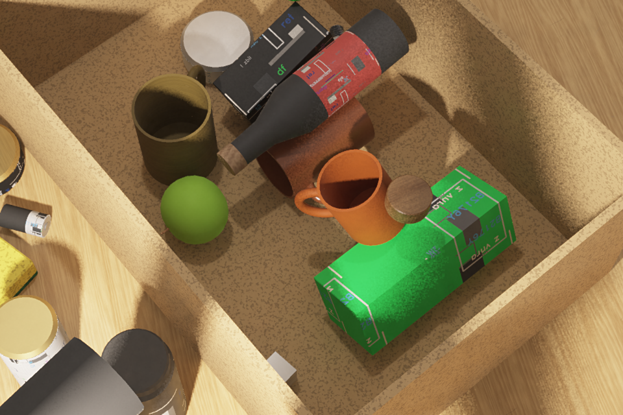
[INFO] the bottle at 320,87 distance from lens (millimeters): 1288
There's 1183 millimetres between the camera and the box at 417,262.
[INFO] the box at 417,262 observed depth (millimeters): 1183
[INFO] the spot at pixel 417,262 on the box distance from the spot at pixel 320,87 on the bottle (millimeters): 198
